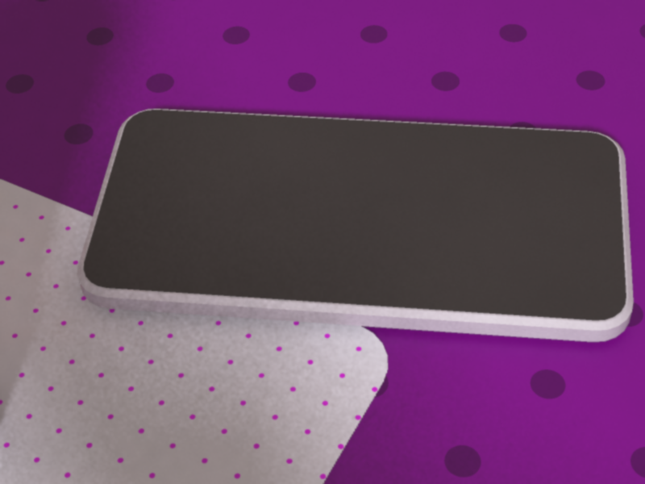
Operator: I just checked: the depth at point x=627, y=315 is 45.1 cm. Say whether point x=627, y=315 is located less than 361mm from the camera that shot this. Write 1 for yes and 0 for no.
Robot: 0
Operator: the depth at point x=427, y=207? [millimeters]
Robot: 485mm
